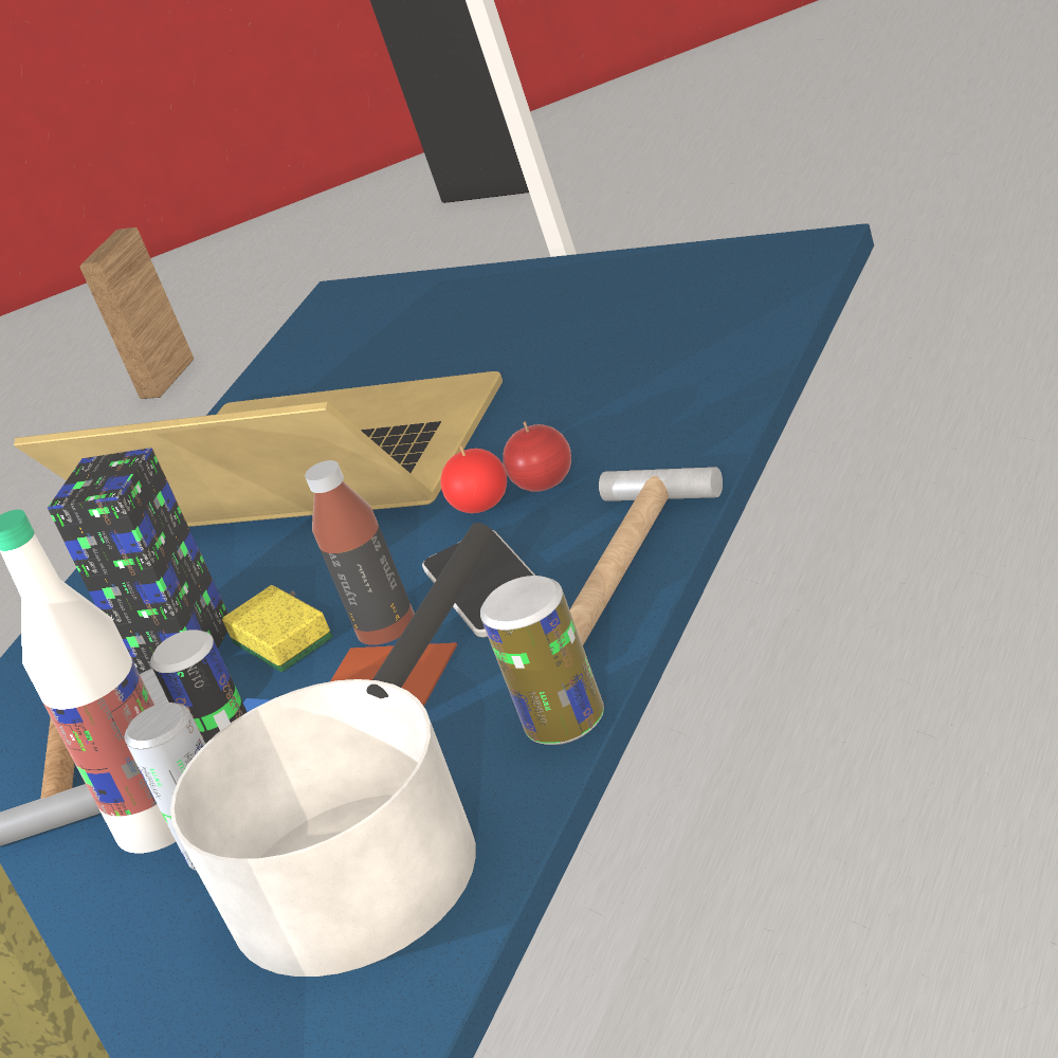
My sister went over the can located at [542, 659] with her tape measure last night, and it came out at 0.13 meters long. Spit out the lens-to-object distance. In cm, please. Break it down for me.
True size = 13.0 cm (your figure)
Edges: (512, 579), (571, 740)
Apparent size = sqrt((571 - 512)**2 + (740 - 579)**2) = 171 px
Focal length ~ 2210 px
Depth = focal length * true size / apparent size = 2210 * 13.0 / 171 = 168.0 cm
